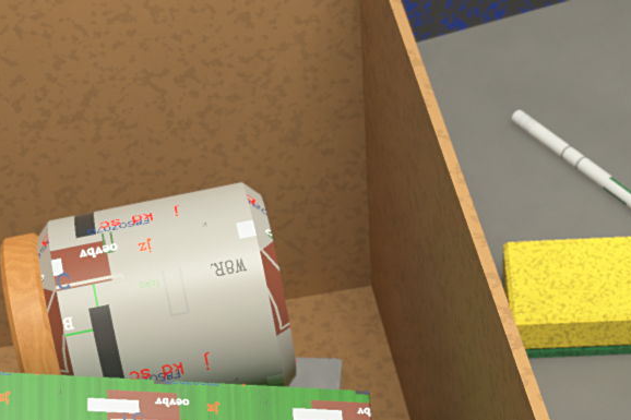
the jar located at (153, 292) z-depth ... 711 millimetres
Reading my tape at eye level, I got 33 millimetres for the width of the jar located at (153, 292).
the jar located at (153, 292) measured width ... 33 millimetres
